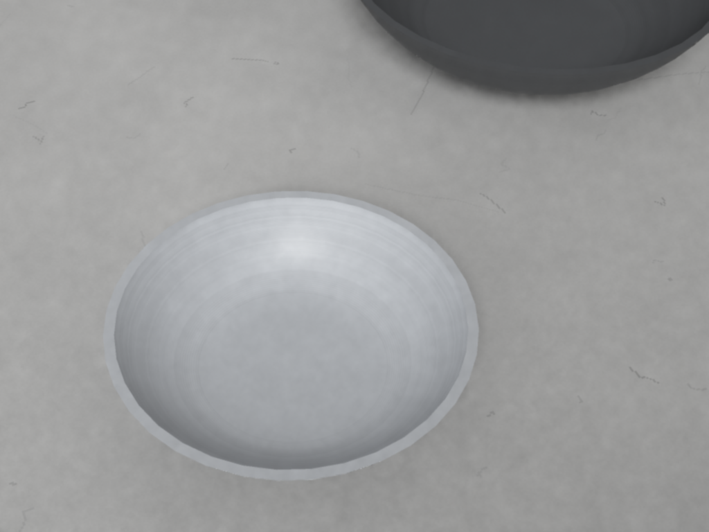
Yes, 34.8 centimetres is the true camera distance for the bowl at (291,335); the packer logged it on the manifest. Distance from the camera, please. Based on your figure, 34.8 centimetres.
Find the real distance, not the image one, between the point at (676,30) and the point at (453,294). I get 16.7 centimetres.
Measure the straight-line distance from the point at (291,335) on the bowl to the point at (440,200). I get 8 centimetres.
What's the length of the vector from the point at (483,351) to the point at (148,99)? 16.4 centimetres
